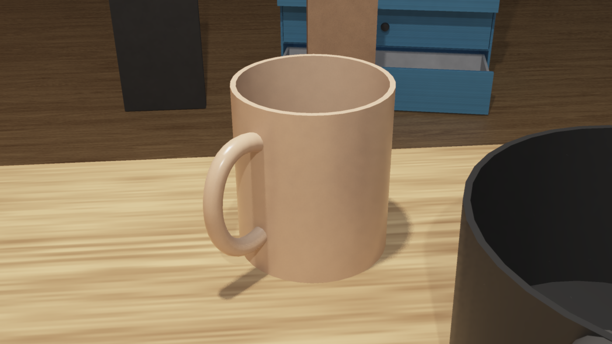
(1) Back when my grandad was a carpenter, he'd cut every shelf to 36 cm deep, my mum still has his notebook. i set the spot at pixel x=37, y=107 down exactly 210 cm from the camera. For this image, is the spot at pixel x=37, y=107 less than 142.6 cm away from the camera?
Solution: no
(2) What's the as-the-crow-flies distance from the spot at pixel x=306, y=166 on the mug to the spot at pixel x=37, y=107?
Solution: ~196 cm
